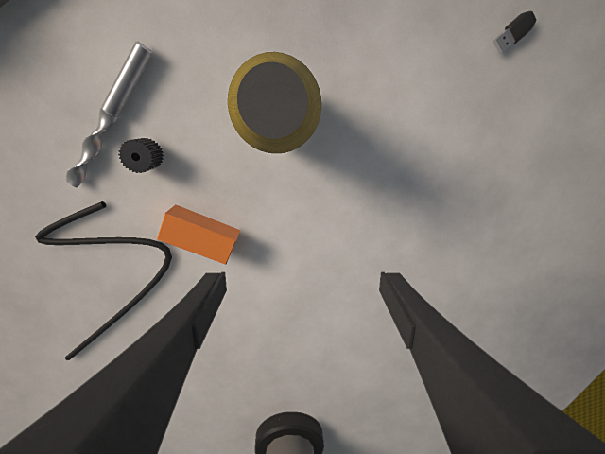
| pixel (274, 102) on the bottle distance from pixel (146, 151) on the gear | 6.1 inches |
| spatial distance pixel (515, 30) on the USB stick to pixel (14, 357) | 22.7 inches |
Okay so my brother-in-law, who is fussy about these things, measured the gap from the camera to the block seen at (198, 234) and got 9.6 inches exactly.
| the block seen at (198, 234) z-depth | 9.6 inches |
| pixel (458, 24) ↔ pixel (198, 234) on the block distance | 10.5 inches |
